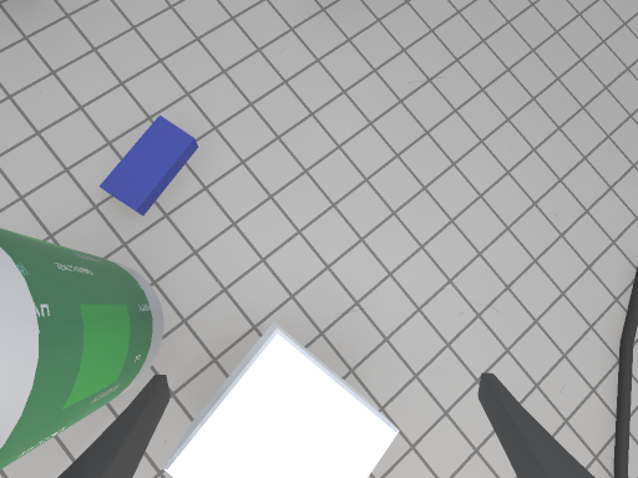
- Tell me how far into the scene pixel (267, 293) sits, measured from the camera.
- 15.3cm
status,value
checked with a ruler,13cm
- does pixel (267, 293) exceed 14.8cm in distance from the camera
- Nope
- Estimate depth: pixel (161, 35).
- 14.1cm
